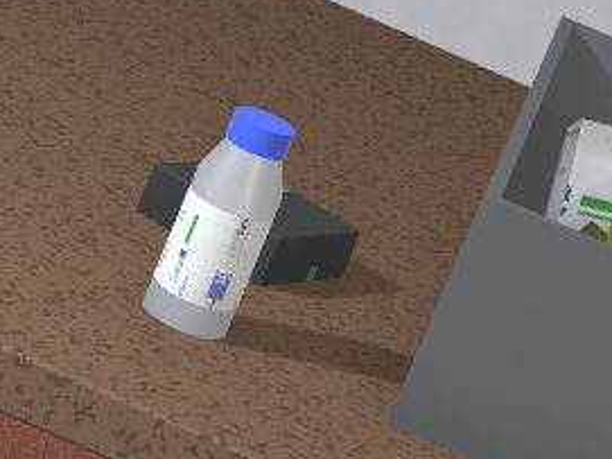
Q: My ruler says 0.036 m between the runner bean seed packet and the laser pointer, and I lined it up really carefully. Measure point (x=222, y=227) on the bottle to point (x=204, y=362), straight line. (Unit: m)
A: Approx. 0.06 m.
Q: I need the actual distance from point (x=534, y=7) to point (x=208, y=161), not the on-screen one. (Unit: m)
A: Approx. 3.74 m.
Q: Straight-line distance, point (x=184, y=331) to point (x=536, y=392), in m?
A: Approx. 0.17 m.
